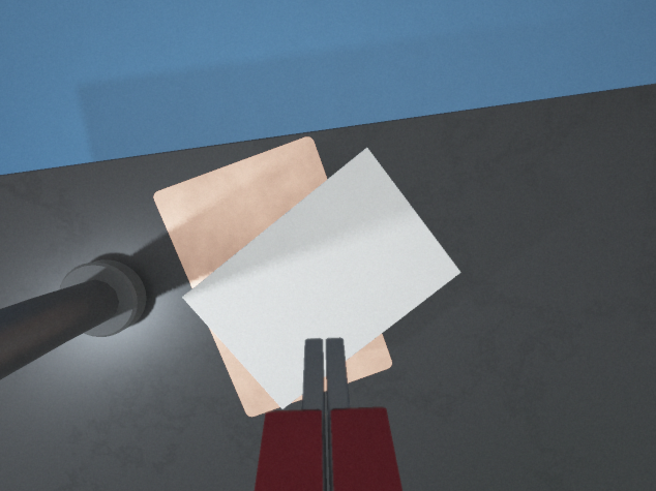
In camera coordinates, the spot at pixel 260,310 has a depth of 26.2 cm.
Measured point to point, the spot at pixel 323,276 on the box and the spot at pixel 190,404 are 27 cm apart.
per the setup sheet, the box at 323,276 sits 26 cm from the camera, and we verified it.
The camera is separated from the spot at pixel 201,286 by 25.7 cm.
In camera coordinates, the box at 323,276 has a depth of 26 cm.
